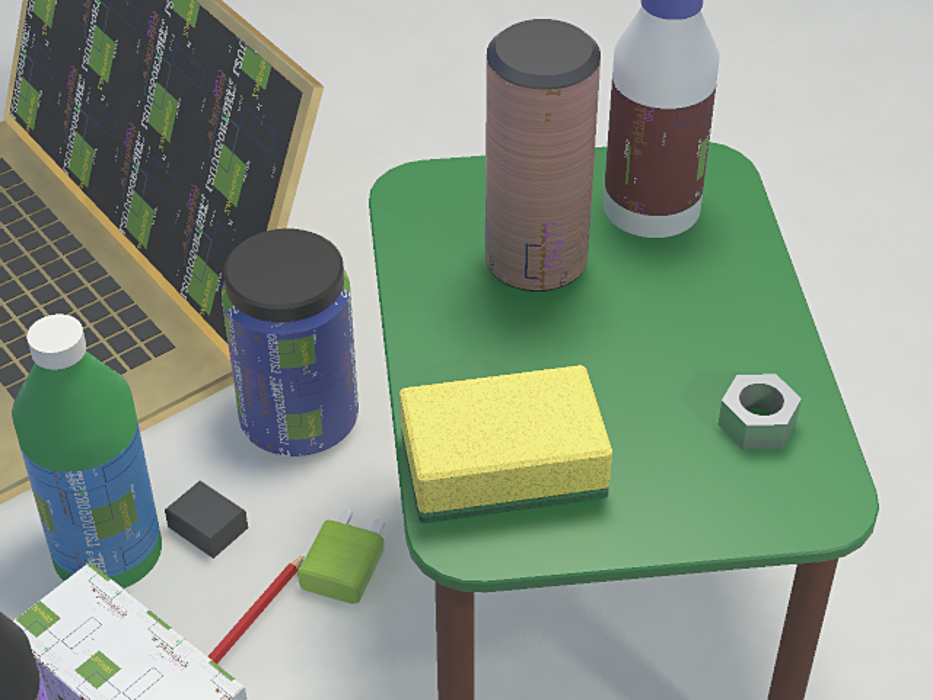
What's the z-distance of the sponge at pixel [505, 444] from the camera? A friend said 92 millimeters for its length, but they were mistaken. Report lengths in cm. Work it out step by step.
Real size ≈ 8.8 cm
Opposite edges: (406, 456), (604, 429)
Size in pixels = √((604 - 406)² + (456 - 429)²) = 200 px
Focal length ≈ 1700 px
Depth = focal length · real size / size in pixels = 1700 · 8.8 / 200 = 74.8 cm
